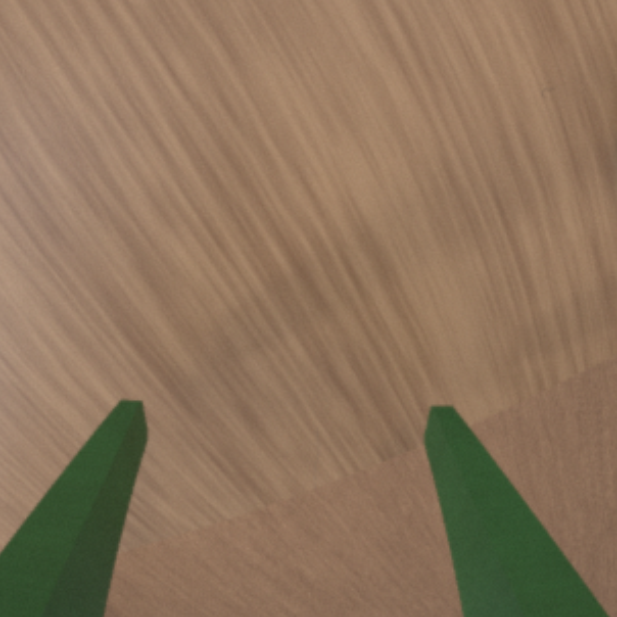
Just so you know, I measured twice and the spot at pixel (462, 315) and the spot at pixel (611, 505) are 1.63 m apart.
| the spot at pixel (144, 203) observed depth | 0.135 m. |
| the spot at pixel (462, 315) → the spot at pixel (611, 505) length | 1.63 m. |
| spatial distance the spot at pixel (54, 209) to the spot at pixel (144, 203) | 0.029 m. |
